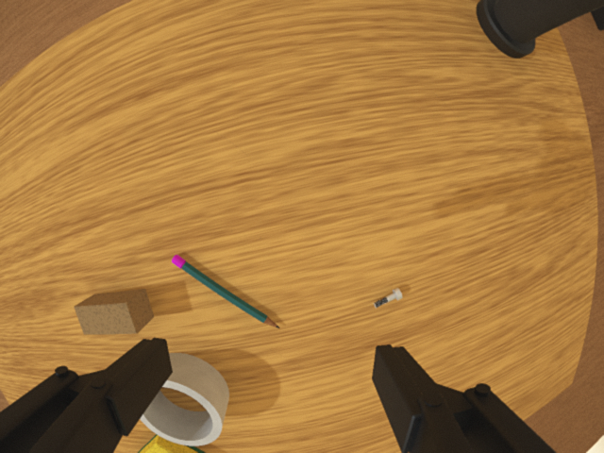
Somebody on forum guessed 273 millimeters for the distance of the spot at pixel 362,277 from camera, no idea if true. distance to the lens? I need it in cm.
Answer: approx. 25.1 cm
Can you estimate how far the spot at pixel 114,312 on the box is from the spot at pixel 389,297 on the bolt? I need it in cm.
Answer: approx. 24.9 cm
